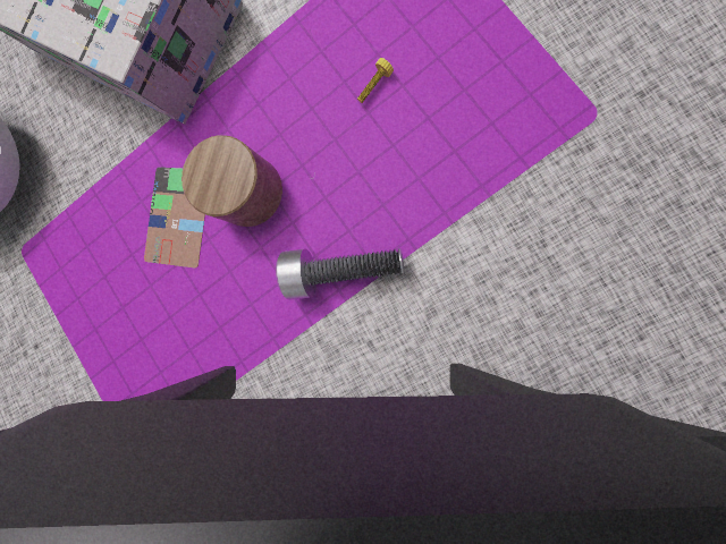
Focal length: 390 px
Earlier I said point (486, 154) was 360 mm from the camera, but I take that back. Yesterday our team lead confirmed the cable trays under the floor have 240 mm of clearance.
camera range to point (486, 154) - 296 mm
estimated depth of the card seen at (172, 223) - 342 mm
